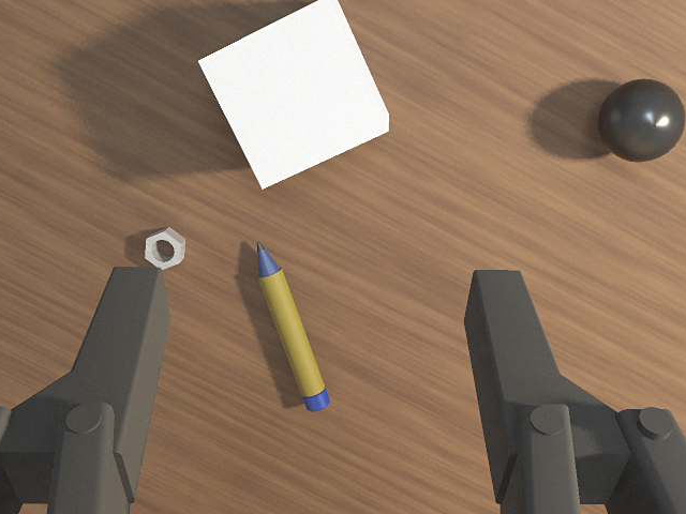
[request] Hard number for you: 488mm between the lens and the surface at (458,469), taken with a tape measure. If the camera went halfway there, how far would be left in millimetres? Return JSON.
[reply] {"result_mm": 244}
